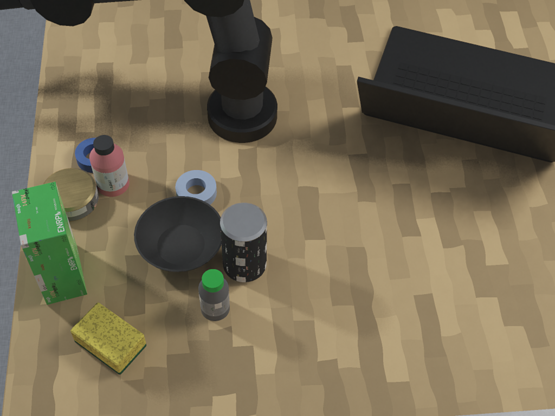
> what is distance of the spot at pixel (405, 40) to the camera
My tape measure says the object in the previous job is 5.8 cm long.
Roughly 153.7 cm from the viewpoint.
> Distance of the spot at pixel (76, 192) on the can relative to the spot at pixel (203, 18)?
Close to 47 cm.
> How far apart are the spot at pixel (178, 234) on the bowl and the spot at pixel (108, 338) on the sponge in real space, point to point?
I get 21.2 cm.
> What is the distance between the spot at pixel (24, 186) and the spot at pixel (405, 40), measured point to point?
Straight line: 133.1 cm.
